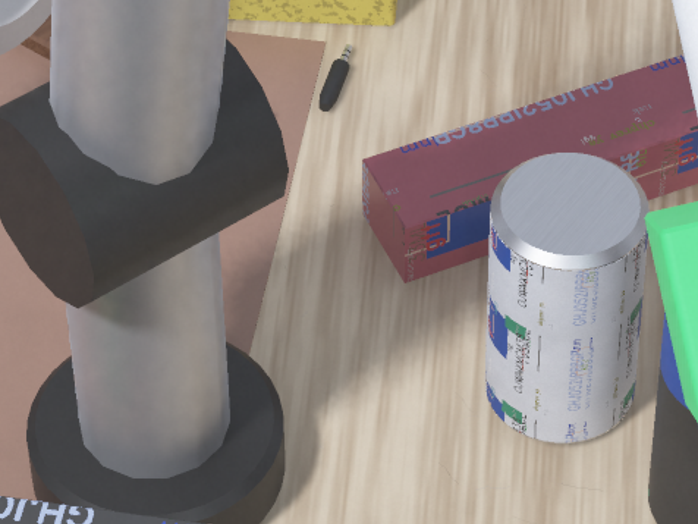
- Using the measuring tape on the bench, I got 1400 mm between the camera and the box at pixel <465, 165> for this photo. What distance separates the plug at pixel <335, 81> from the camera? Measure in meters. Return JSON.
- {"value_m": 1.48}
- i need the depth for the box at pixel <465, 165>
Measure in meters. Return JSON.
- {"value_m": 1.4}
